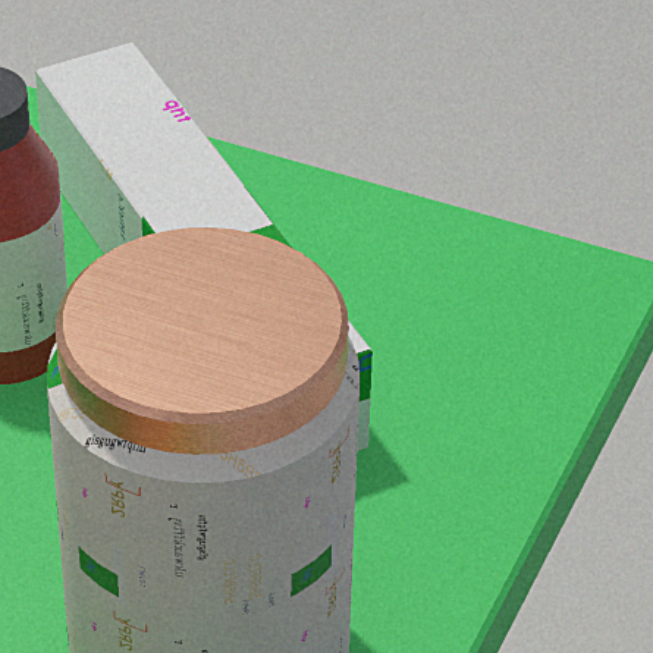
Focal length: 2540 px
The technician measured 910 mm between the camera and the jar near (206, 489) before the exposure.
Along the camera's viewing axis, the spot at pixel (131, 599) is 959 mm out.
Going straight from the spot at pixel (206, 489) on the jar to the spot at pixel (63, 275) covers 291 mm.
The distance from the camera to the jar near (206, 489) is 910 mm.
